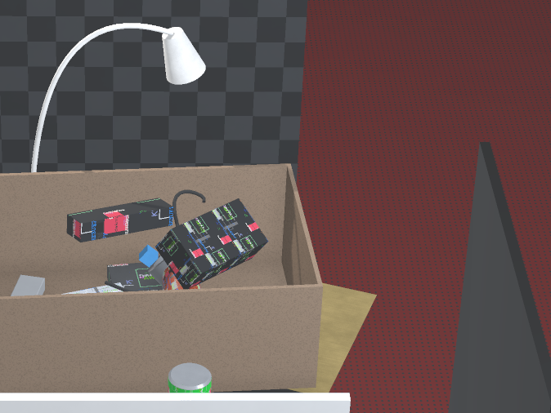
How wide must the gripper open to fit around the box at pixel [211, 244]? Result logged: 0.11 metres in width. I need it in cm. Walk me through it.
True size ≈ 11.0 cm (from the question)
So the width is 11.0 cm.
